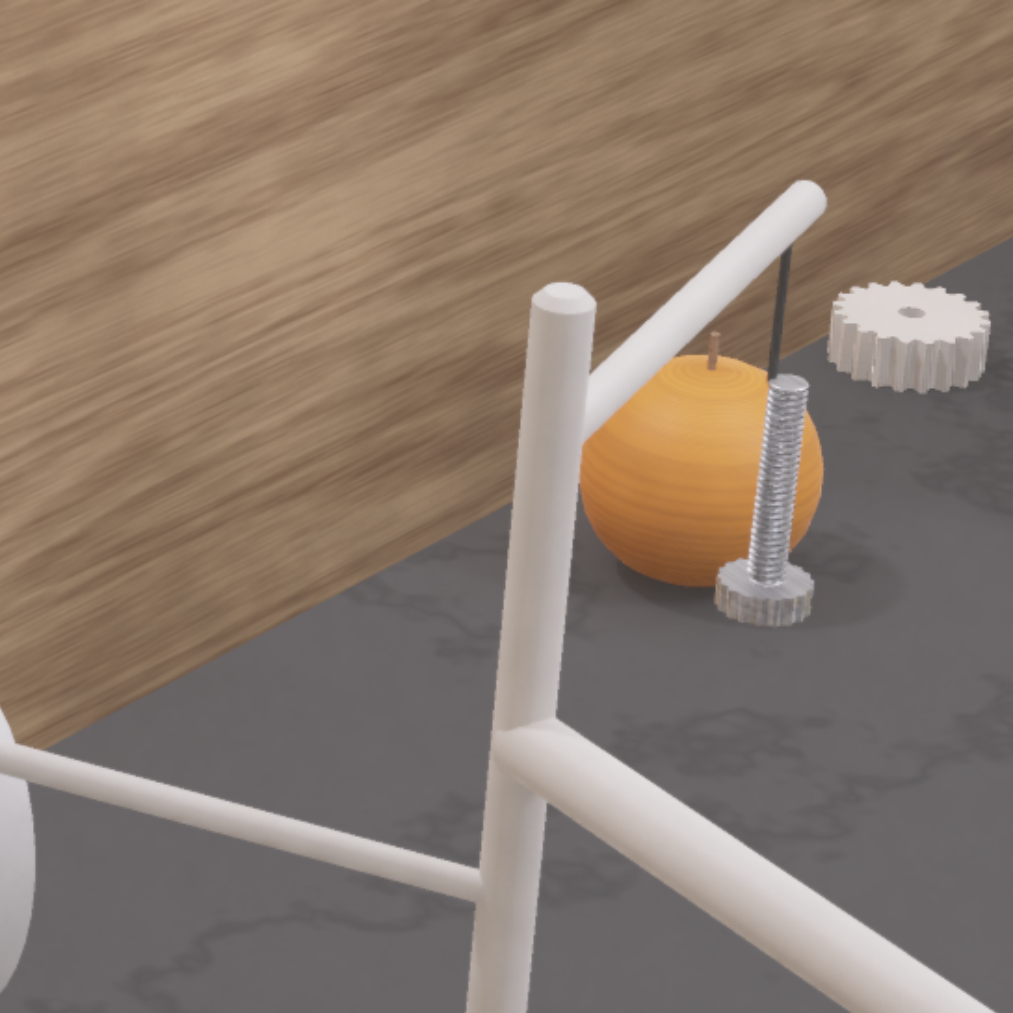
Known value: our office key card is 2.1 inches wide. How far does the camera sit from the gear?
about 60 inches
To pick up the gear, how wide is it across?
about 2 inches
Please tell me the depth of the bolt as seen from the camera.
about 41 inches
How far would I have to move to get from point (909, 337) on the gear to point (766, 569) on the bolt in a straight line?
about 20 inches
